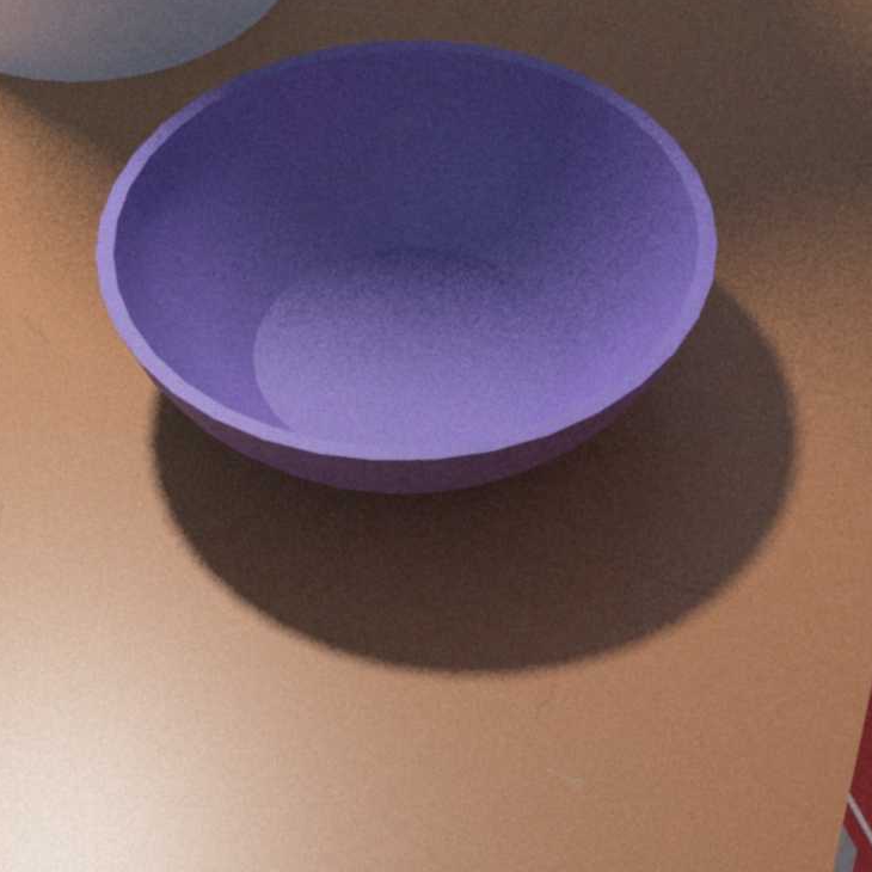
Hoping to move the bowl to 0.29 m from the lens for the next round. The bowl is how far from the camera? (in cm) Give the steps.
True size ≈ 10.5 cm
Edges: (97, 266), (713, 266)
Apparent size = 713 - 97 = 616 px
Focal length ≈ 2350 px
Depth = focal length × true size / apparent size = 2350 × 10.5 / 616 = 40.1 cm
